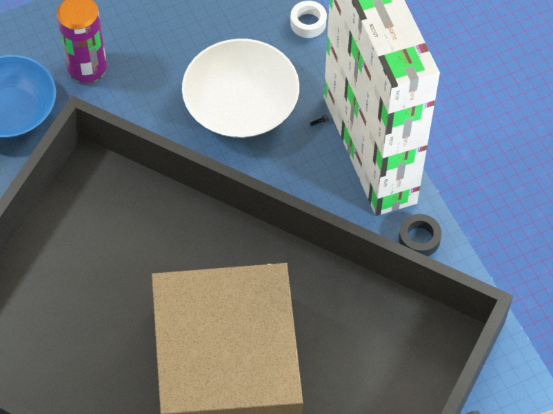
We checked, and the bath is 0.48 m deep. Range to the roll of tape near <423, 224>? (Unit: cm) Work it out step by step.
Actual size: about 5.2 cm
Edges: (401, 224), (440, 241)
Size in pixels = sqrt((440 - 401)^2 + (241 - 224)^2) = 43 px
Focal length: about 1560 px
Distance = focal length * actual size / size in pixels = 1560 * 5.2 / 43 = 188.7 cm
